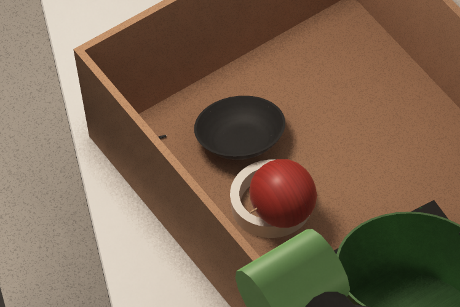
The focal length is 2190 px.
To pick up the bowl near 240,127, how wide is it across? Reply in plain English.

0.11 m or so.

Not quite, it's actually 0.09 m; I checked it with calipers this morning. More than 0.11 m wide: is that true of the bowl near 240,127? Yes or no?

no

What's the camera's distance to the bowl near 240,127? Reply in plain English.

The depth is 2.2 m.

